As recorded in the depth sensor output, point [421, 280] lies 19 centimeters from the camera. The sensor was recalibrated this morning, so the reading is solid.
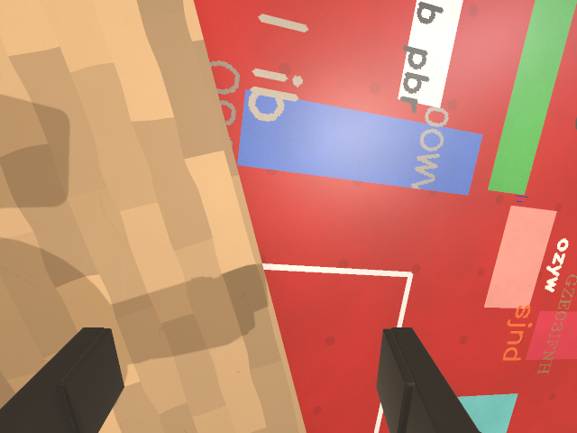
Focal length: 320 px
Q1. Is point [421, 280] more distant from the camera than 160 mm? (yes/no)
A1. Yes.

